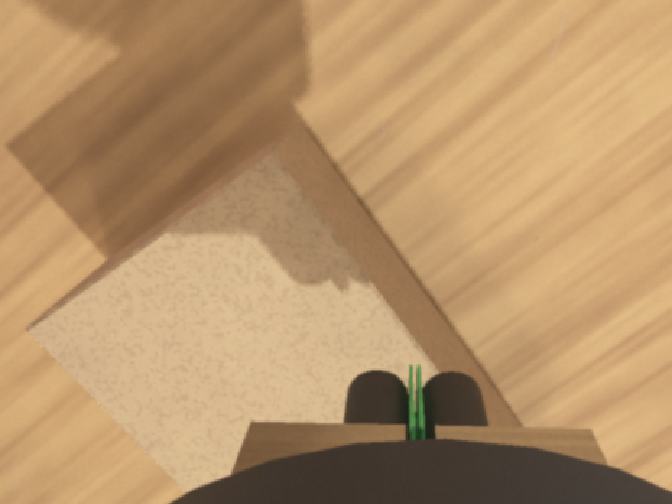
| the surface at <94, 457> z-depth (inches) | 8 |
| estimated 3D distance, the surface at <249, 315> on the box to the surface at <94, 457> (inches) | 4 |
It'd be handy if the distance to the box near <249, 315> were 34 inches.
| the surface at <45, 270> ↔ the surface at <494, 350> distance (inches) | 5 |
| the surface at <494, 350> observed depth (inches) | 7 |
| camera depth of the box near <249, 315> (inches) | 5 |
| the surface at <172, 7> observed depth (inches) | 6 |
